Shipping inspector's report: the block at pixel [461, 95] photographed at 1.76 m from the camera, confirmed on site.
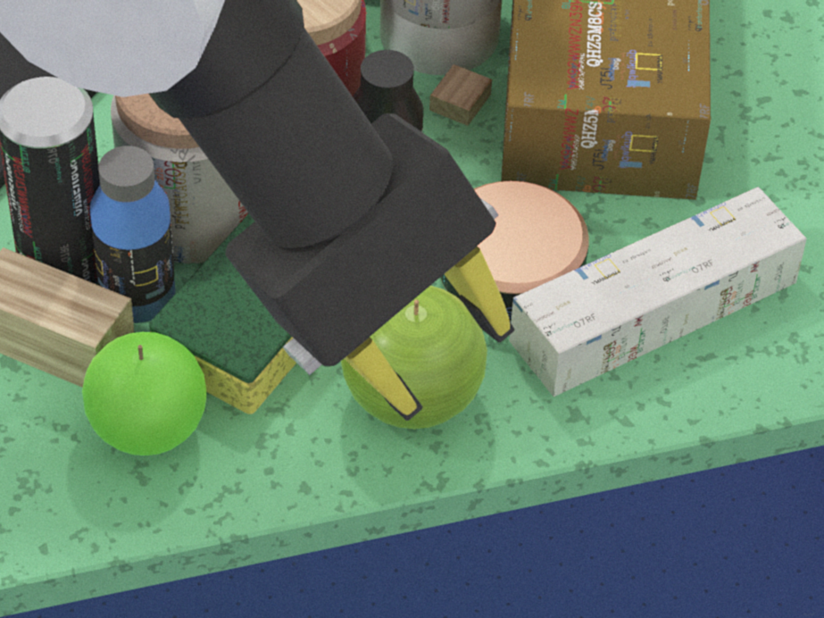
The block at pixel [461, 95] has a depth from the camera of 1.76 m.
